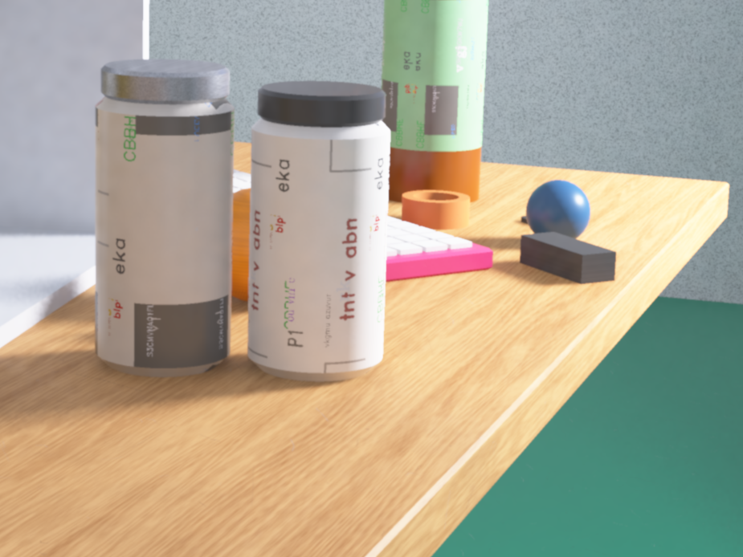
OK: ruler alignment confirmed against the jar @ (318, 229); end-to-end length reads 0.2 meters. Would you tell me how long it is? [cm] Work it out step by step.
Physical size ≈ 20.0 cm (your figure)
So the length is 20.0 cm.
